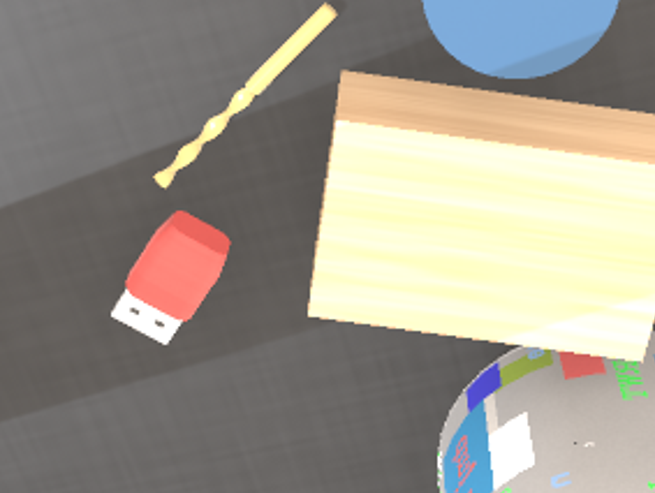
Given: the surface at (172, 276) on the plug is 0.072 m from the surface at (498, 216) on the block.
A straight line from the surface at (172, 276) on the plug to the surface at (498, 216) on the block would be 0.072 m long.
